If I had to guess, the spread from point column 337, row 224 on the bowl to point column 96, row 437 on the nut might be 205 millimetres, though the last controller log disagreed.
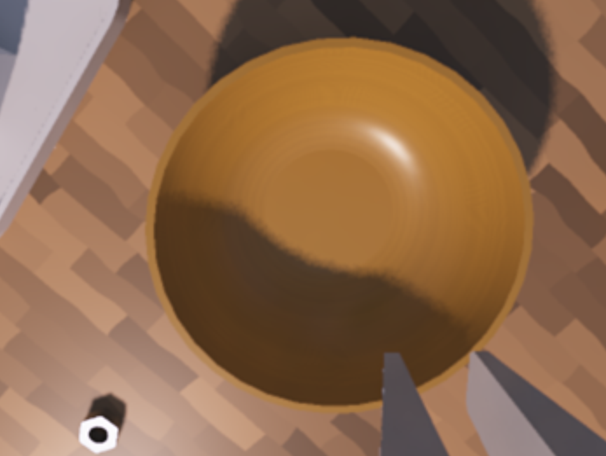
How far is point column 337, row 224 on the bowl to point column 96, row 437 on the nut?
151 millimetres
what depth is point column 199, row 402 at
275 millimetres
